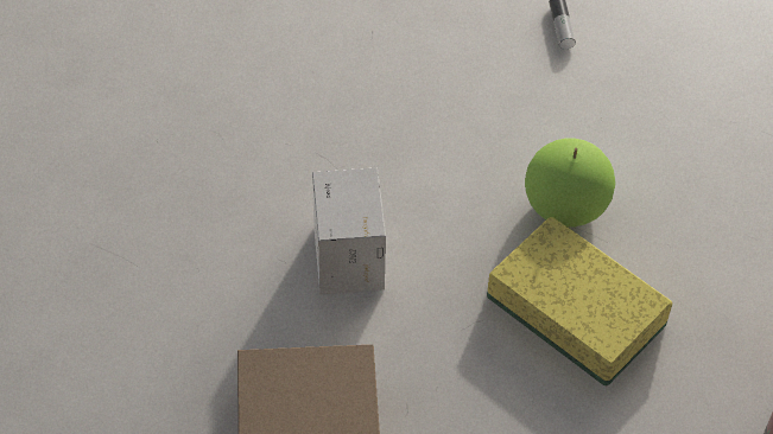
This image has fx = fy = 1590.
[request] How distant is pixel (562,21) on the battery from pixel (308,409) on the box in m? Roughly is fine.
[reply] 0.44m
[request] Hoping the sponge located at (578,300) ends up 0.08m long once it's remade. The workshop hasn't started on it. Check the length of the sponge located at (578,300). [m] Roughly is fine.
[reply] 0.12m
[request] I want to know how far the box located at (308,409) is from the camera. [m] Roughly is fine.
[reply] 1.08m
